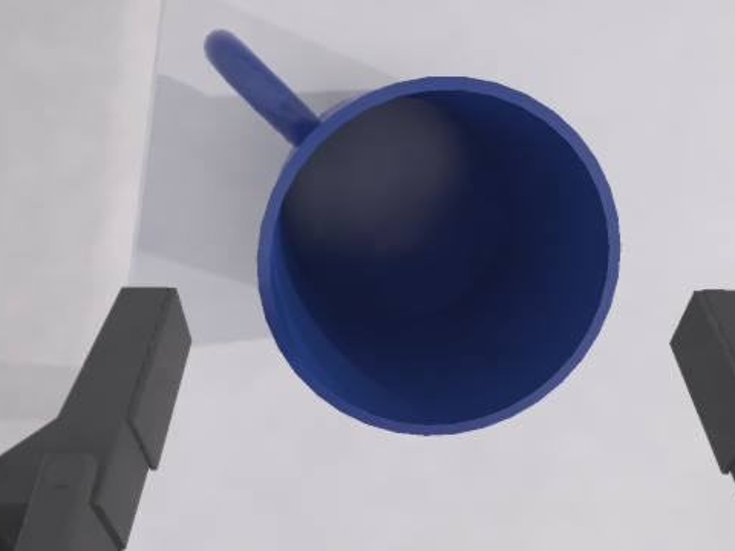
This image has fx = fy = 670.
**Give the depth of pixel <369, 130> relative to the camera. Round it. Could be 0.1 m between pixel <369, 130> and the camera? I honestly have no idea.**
0.24 m.

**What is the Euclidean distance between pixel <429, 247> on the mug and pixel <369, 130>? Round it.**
0.05 m.

